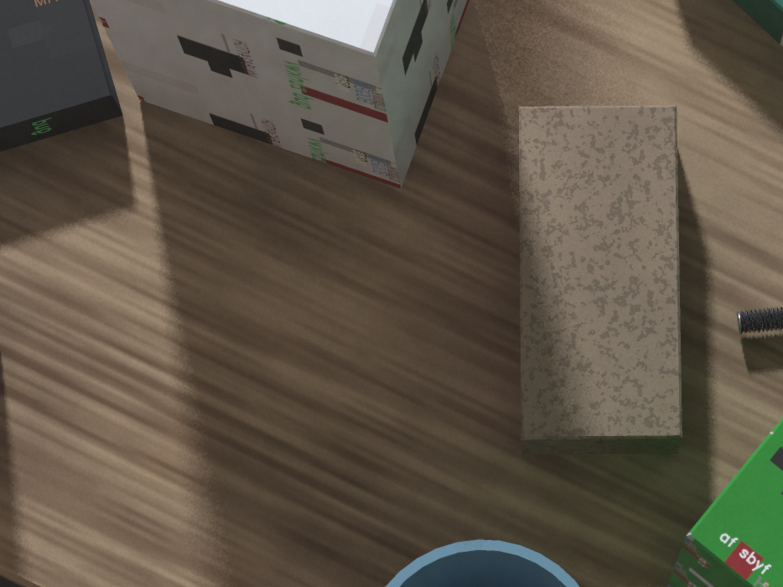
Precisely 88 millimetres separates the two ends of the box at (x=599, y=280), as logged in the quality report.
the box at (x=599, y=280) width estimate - 40 millimetres
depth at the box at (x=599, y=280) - 849 millimetres
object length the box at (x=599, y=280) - 88 millimetres
